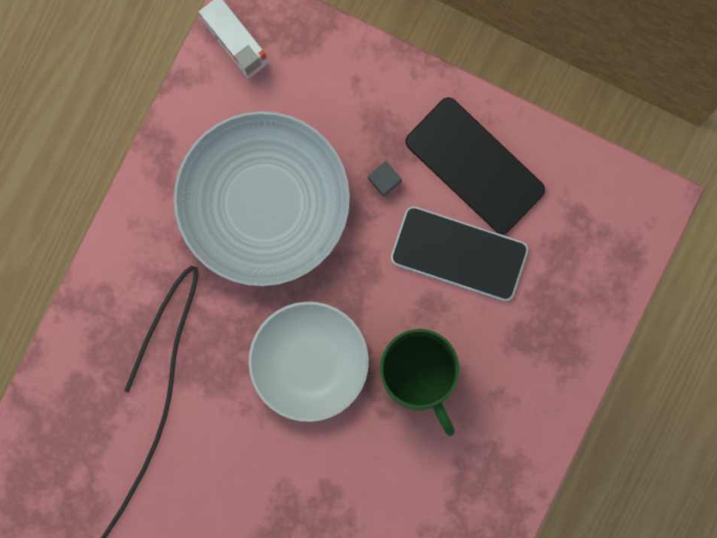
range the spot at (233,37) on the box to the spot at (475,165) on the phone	30 cm
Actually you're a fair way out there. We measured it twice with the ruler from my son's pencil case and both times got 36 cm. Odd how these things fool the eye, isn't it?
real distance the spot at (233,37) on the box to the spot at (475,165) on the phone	36 cm
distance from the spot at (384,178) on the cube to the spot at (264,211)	17 cm
